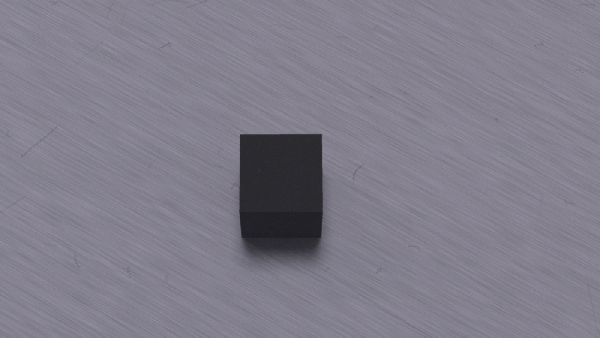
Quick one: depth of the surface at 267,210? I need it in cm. 68.7 cm
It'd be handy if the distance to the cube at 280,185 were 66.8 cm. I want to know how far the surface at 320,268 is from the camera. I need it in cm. 71.5 cm
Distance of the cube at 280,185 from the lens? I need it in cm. 69 cm
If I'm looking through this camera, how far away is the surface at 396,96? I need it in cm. 74.3 cm
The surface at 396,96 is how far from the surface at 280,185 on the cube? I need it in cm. 8.4 cm
